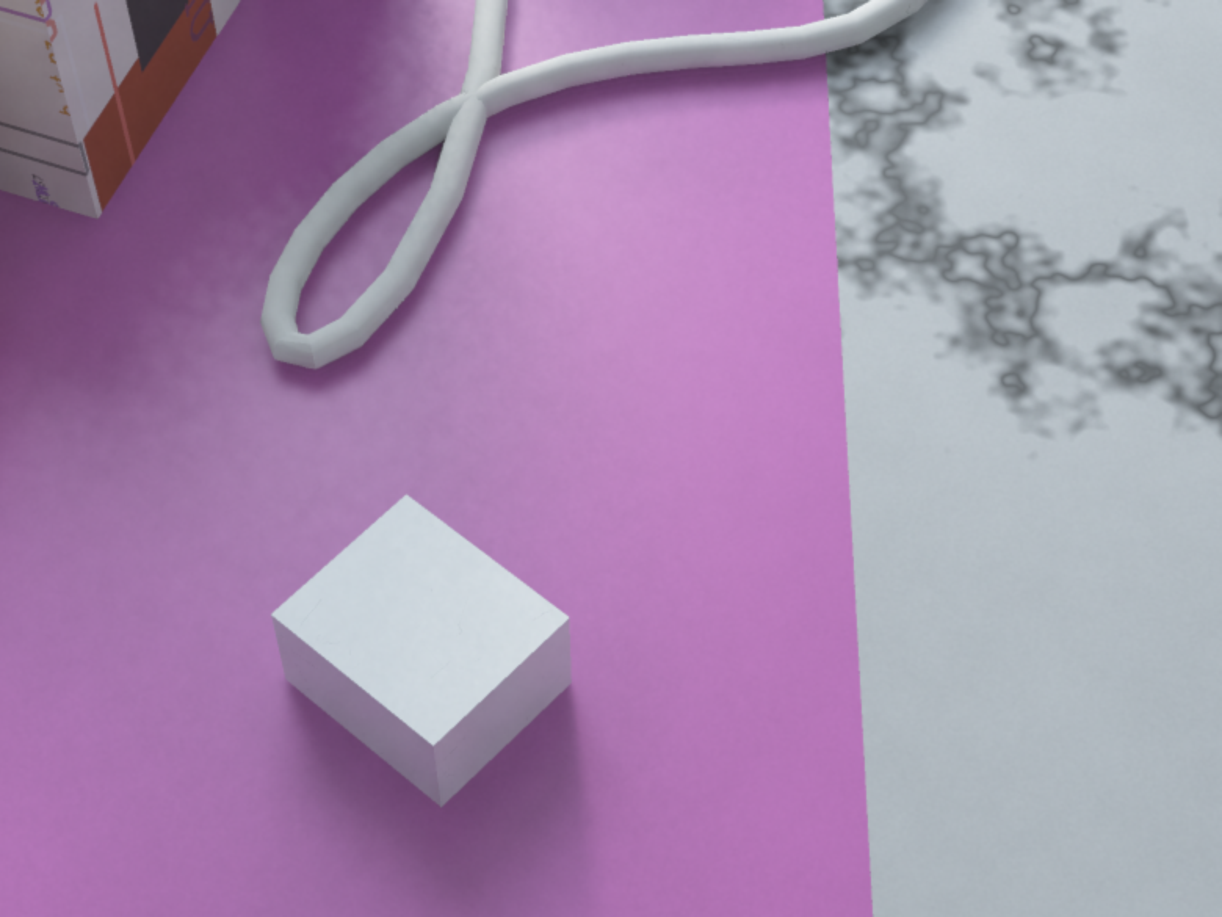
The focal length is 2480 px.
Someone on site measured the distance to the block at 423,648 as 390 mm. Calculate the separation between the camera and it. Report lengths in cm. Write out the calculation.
Depth = 39.0 cm (your figure)
So the depth is 39.0 cm.
